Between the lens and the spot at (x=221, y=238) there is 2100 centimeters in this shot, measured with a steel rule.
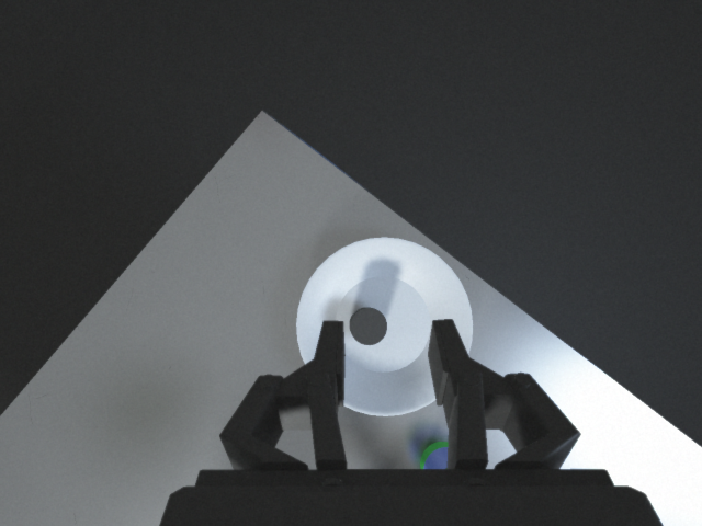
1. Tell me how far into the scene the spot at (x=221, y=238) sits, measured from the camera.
I think there's been a mix-up: it looks like 38.6 centimeters, not 2100 centimeters.
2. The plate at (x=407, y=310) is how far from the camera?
38.1 centimeters.
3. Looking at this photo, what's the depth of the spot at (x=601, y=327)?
116.2 centimeters.
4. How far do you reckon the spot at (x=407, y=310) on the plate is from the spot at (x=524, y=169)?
100.9 centimeters.
